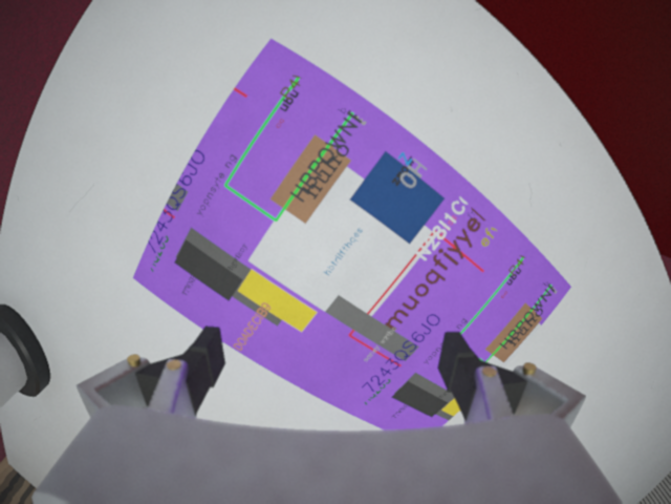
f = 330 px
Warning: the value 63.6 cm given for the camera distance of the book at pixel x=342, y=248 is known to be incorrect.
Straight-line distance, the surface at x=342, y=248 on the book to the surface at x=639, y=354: 29.2 cm.
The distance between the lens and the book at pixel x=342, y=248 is 14.5 cm.
